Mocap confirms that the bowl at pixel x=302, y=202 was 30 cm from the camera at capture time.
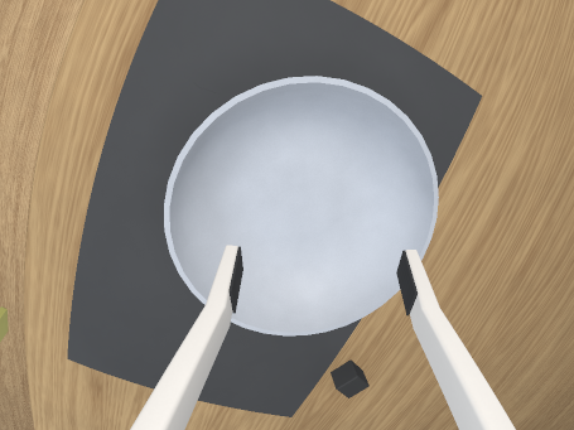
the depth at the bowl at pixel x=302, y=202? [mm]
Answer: 300 mm.
